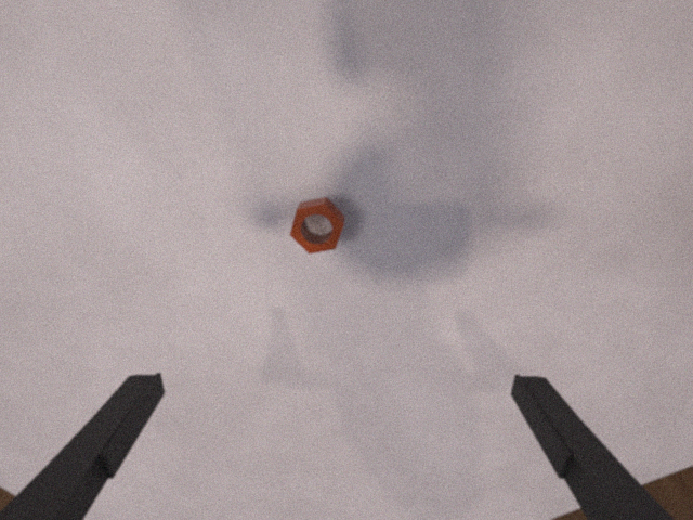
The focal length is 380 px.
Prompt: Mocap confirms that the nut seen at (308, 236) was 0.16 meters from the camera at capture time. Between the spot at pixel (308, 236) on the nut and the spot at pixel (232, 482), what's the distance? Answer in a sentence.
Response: Measured point to point, the spot at pixel (308, 236) on the nut and the spot at pixel (232, 482) are 0.176 meters apart.

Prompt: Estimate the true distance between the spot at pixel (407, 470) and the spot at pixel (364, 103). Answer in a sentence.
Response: The segment joining the spot at pixel (407, 470) and the spot at pixel (364, 103) has a length of 0.206 meters.

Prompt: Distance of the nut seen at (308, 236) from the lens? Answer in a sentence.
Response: The depth at the nut seen at (308, 236) is 0.16 meters.

